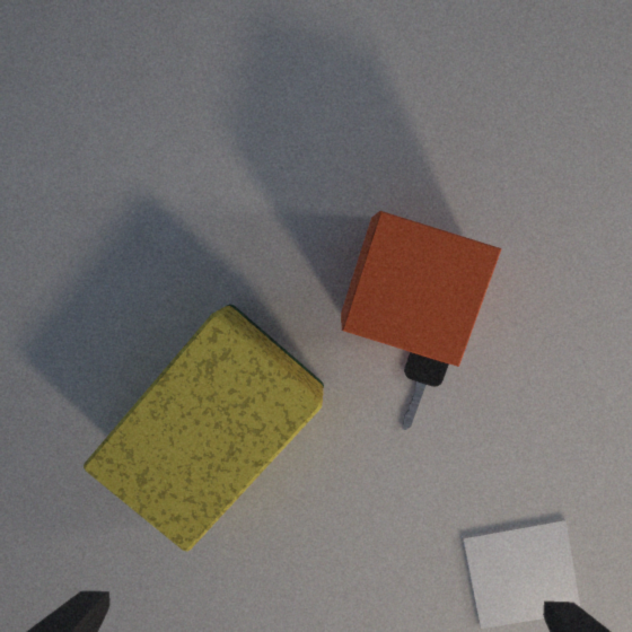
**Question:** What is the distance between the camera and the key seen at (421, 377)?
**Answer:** approximately 28.2 centimeters

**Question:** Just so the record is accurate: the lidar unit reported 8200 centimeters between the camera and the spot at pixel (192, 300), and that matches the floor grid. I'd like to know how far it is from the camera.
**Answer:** I think there's been a mix-up: it looks like 28.4 centimeters, not 8200 centimeters.

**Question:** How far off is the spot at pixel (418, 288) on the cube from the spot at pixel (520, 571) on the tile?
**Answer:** approximately 19.4 centimeters

